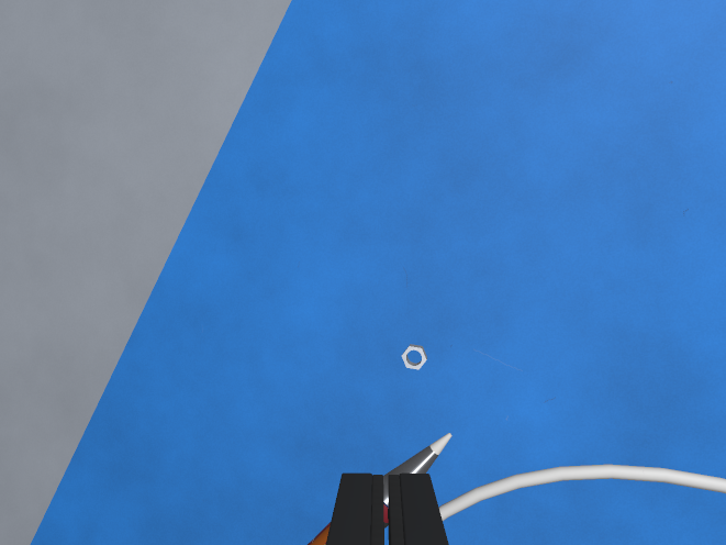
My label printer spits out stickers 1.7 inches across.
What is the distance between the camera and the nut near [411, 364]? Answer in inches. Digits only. 7.6
